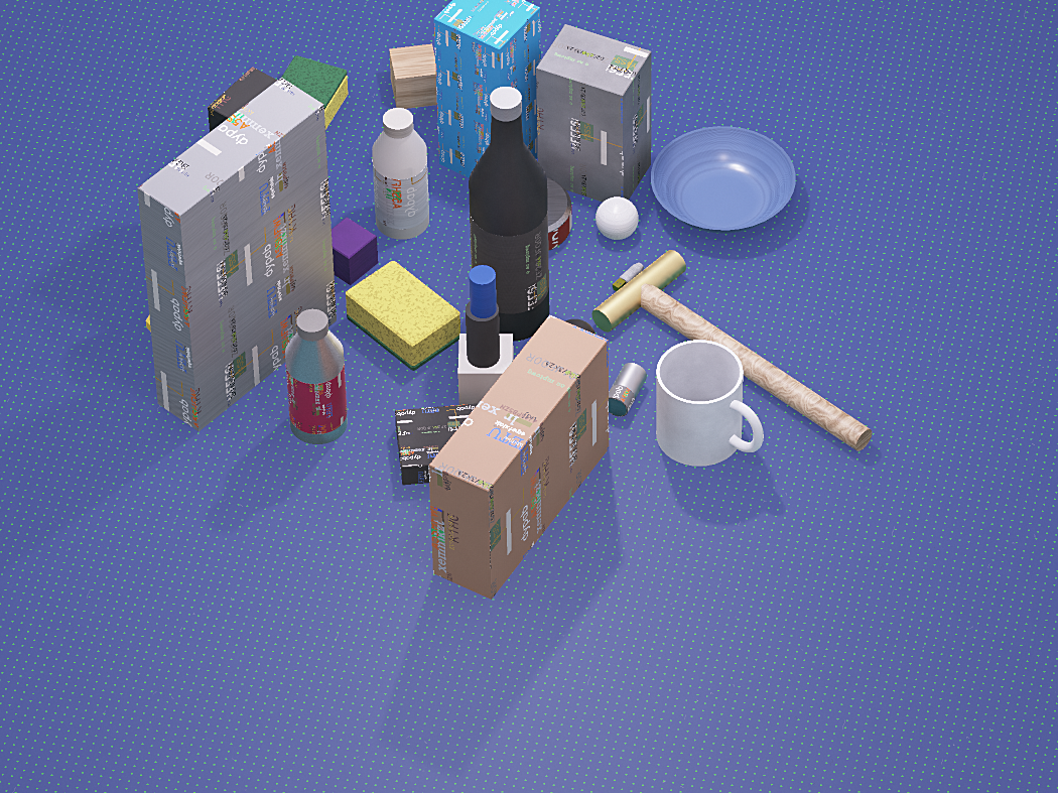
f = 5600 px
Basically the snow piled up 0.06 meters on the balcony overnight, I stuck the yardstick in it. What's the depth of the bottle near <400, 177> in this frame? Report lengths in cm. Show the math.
Real size: about 5.3 cm
Opposite edges: (373, 175), (426, 172)
Size in the image = sqrt((426 - 373)^2 + (175 - 172)^2) = 53 px
Distance from the camera = focal length * real size / size in the image = 5600 * 5.3 / 53 = 560.0 cm
